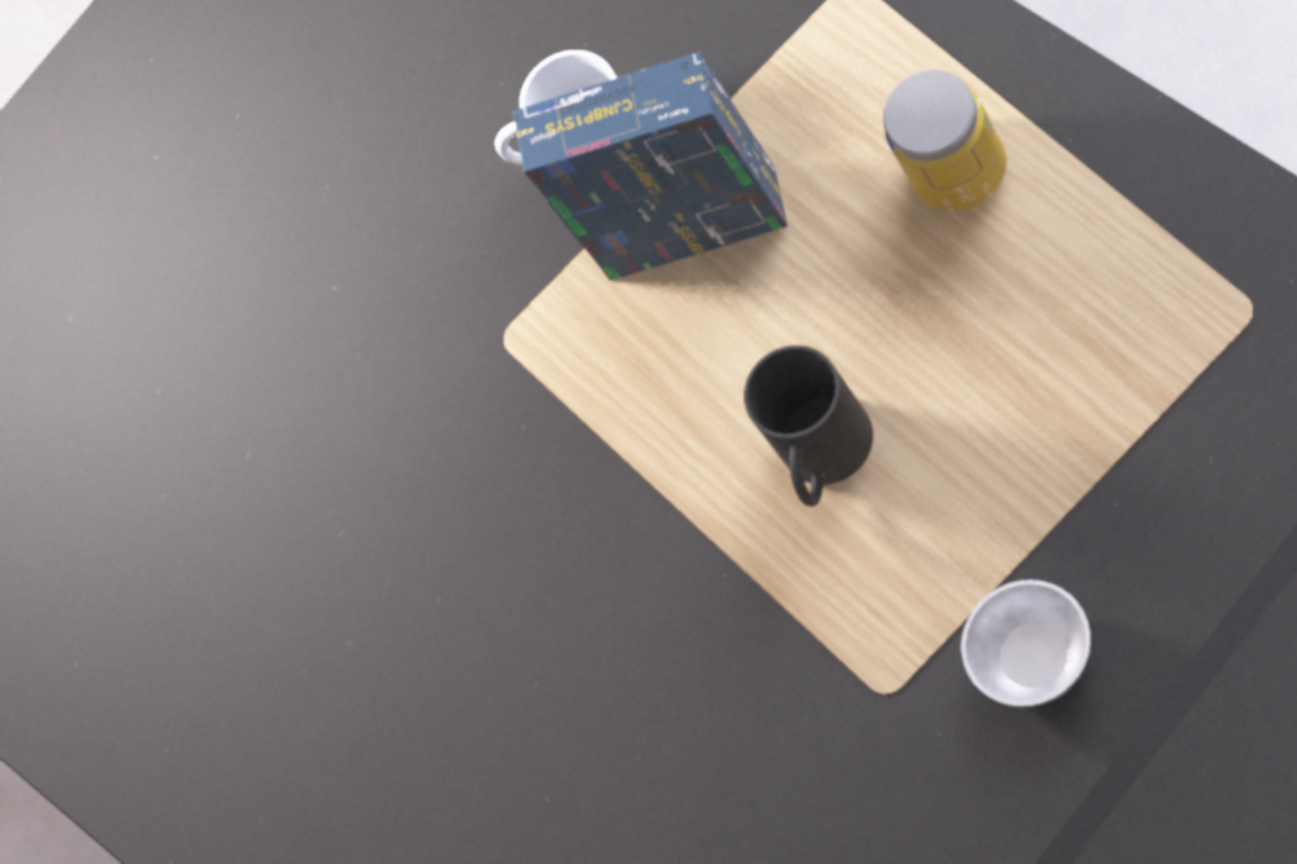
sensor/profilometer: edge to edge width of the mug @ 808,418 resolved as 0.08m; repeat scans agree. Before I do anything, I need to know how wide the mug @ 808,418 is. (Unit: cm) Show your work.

True size ≈ 8.0 cm (given)
No estimate is needed, so the answer is 8.0 cm.
